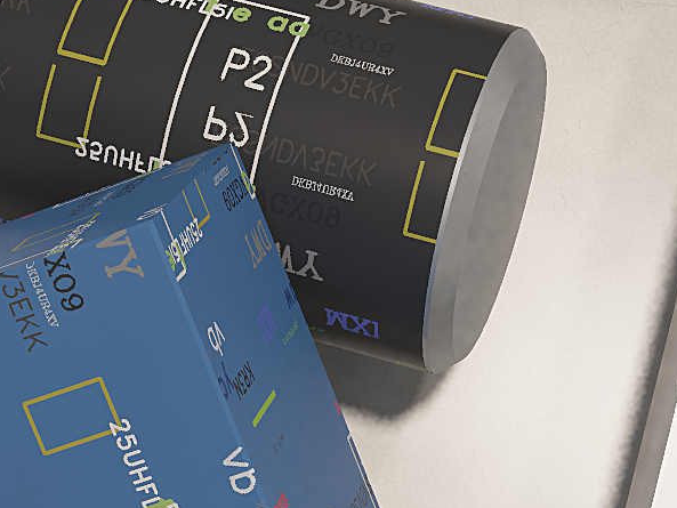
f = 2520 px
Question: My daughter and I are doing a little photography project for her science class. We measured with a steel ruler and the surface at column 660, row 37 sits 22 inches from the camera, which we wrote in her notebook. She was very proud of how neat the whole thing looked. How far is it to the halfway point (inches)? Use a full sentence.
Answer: That comes to 11 inches.

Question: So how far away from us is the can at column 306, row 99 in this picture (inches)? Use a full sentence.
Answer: Seen from the camera, the can at column 306, row 99 lies at a depth of 18.4 inches.

